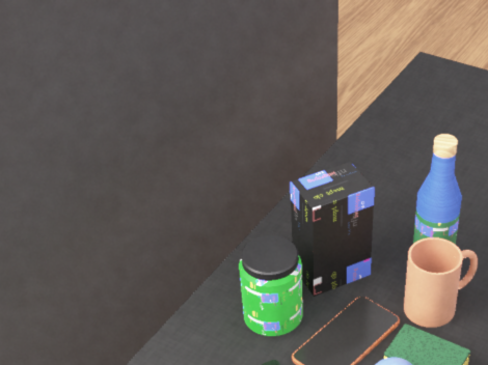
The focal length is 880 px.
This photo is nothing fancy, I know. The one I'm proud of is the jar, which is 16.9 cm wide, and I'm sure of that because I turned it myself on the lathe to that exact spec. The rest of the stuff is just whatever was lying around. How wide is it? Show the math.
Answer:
Physical span = 16.9 cm (as stated)
No estimate is needed, so the answer is 16.9 cm.
